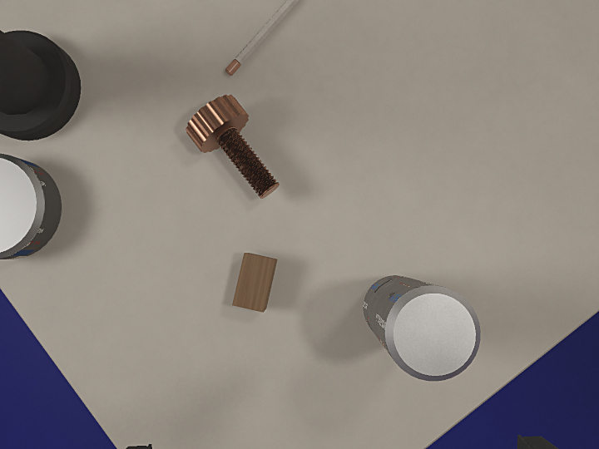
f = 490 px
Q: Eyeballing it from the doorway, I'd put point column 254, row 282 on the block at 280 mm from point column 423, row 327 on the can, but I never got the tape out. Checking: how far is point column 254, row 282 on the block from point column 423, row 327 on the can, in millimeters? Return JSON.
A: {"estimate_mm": 153}
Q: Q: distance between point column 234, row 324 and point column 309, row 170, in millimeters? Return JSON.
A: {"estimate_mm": 144}
